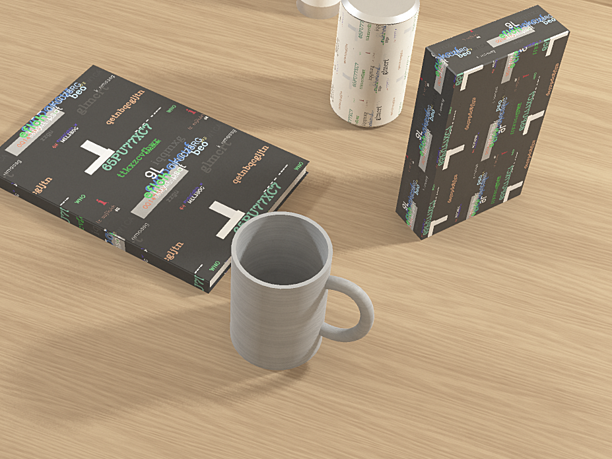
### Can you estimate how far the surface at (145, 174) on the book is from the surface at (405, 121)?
24.3 cm

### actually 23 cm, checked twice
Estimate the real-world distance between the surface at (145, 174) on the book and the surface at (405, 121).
23 cm

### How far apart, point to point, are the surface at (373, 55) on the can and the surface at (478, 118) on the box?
12.9 cm

